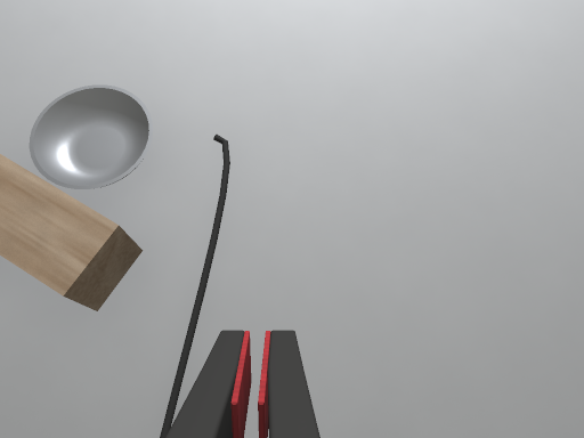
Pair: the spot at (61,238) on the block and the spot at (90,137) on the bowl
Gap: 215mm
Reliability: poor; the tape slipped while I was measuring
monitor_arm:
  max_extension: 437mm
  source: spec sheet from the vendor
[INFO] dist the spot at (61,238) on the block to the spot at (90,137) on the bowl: 116mm
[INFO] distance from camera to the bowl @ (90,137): 364mm
